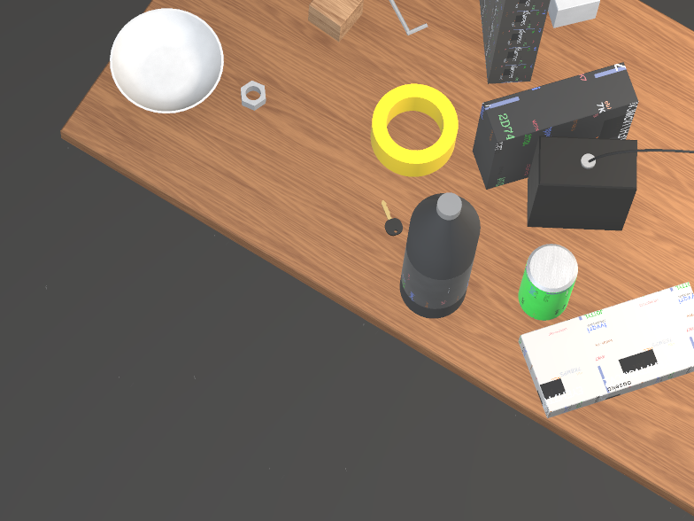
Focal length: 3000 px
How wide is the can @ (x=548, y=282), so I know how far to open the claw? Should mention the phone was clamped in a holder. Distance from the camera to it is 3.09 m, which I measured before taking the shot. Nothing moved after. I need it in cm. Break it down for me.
Distance from the camera ≈ 309.0 cm, as given
Edge pixels: (523, 274), (572, 290)
Size in the image = √((572 - 523)² + (290 - 274)²) = 52 px
Physical size = distance from the camera × size in the image / focal length = 309.0 × 52 / 3000 = 5.4 cm
